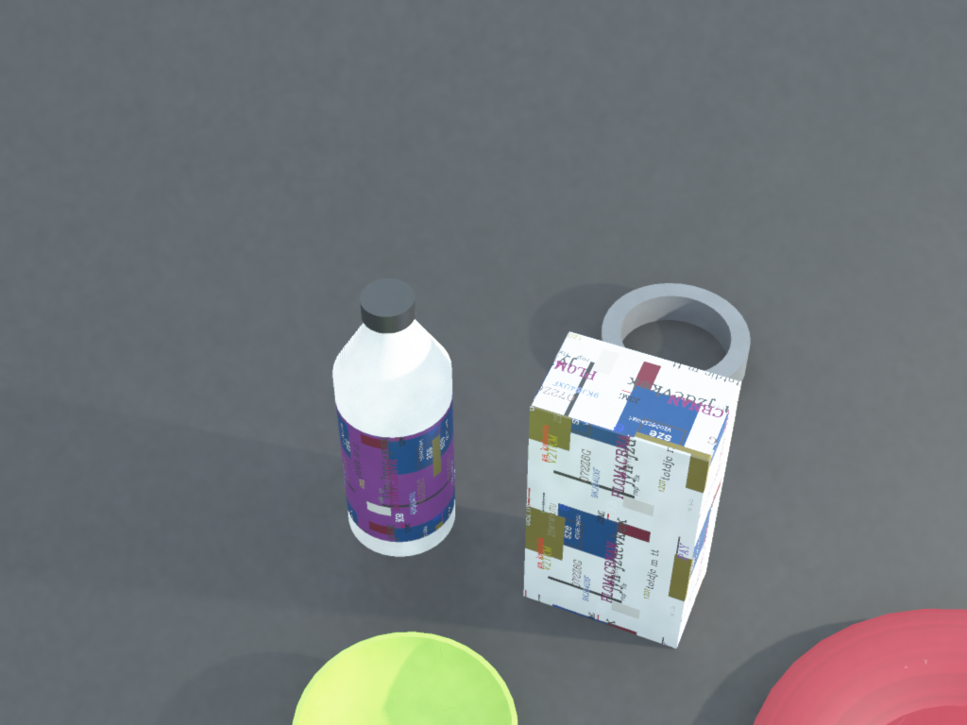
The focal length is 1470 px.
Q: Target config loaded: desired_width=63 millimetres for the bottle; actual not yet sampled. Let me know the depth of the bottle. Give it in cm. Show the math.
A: Actual span ≈ 6.5 cm
Endpoints: (338, 422), (452, 412)
Span in the image = sqrt((452 - 338)^2 + (422 - 412)^2) = 114 px
Depth = focal length * actual span / span in the image = 1470 * 6.5 / 114 = 83.8 cm
